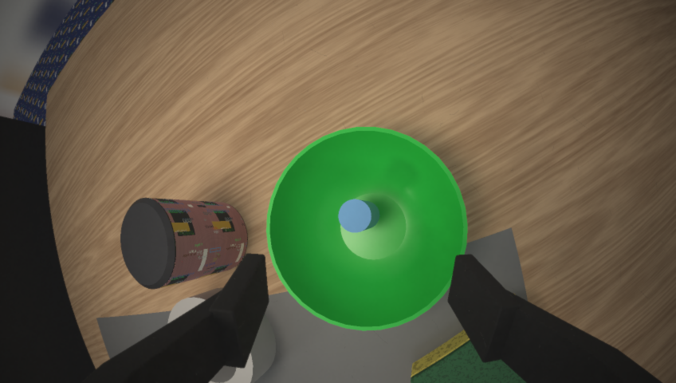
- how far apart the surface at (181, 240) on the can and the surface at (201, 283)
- 136 mm
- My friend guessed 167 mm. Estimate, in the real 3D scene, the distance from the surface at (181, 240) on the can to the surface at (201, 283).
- 136 mm
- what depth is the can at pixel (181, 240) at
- 201 mm
